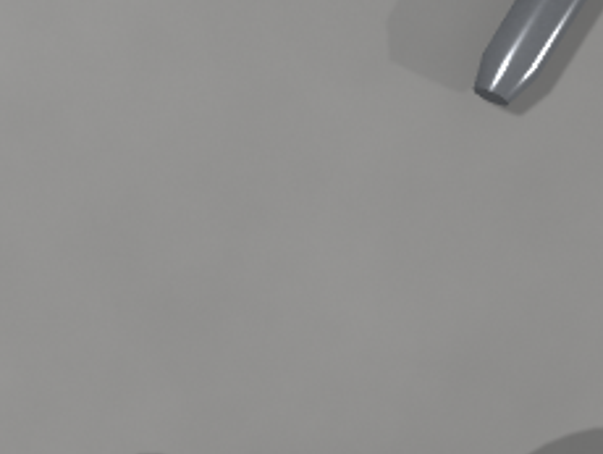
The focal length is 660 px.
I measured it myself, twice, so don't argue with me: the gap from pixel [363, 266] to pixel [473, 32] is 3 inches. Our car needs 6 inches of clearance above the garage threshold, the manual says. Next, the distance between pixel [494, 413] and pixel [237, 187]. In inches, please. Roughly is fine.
5 inches
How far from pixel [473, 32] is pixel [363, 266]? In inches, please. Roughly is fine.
3 inches
